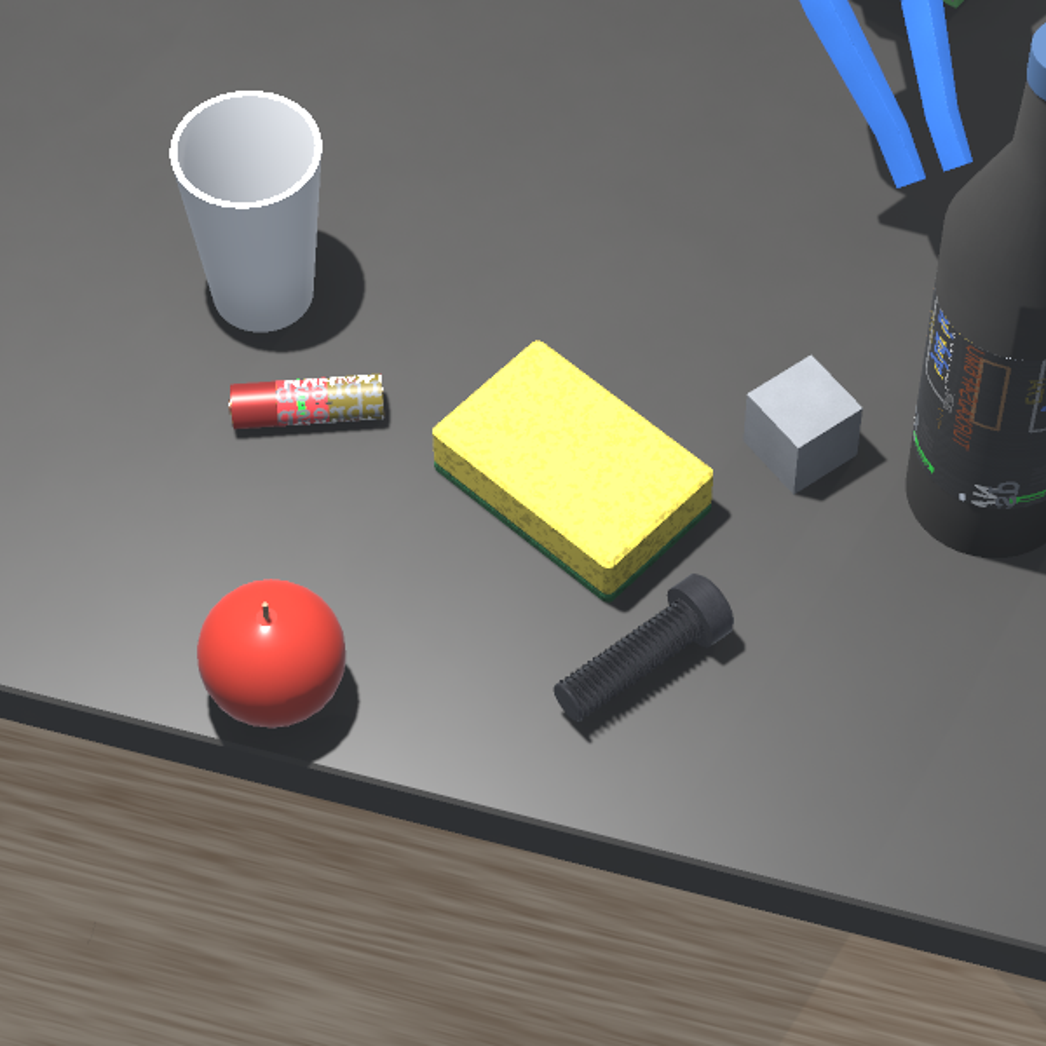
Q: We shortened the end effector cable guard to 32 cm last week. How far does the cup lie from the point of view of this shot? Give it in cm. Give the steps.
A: True span: about 6.2 cm
Edge pixels: (191, 230), (318, 191)
Apparent span = sqrt((318 - 191)^2 + (230 - 191)^2) = 133 px
Focal length: about 3390 px
Distance = focal length * true span / apparent span = 3390 * 6.2 / 133 = 158.0 cm
